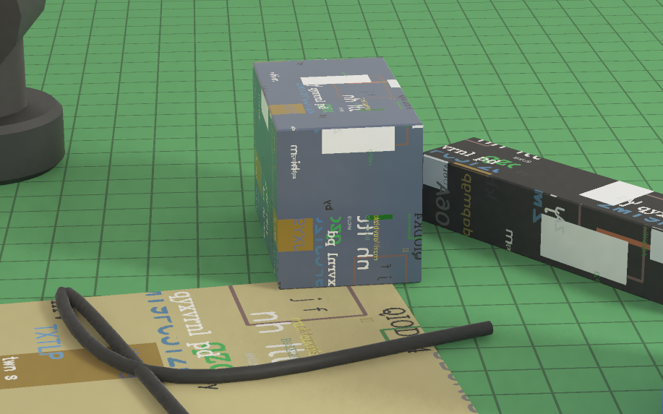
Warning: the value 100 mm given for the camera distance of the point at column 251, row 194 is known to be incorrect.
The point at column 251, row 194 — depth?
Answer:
It's roughly 1113 mm from the lens.
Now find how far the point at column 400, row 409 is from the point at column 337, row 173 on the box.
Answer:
Just about 153 mm.
